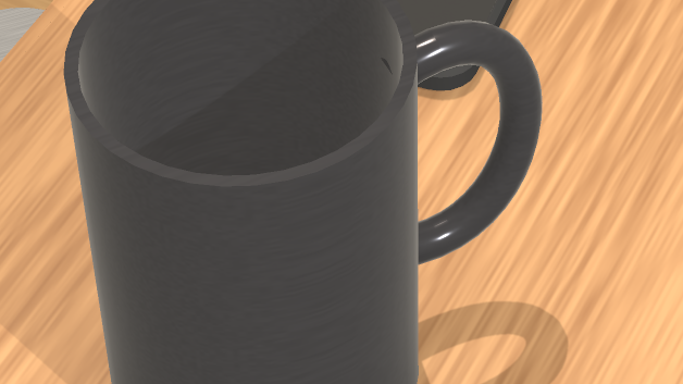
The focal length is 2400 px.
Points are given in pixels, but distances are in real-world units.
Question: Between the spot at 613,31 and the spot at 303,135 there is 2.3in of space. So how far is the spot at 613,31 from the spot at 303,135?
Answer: 2.3in

